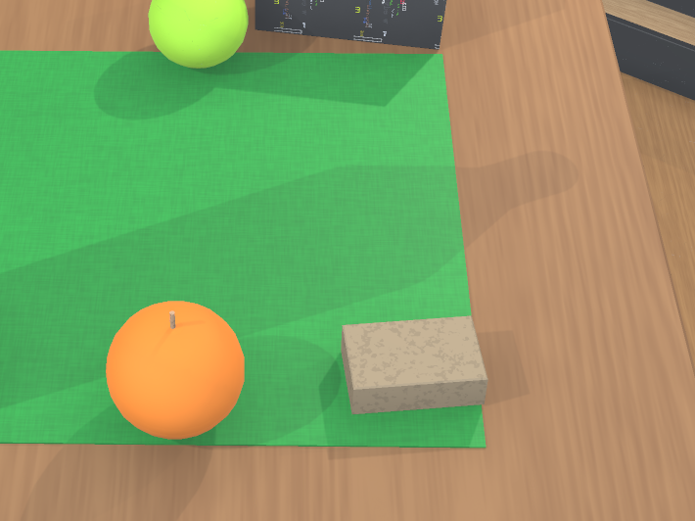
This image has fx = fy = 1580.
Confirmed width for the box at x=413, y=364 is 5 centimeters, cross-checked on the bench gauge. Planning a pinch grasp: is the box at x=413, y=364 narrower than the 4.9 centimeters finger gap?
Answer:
no
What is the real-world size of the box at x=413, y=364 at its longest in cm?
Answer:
7.5 centimeters
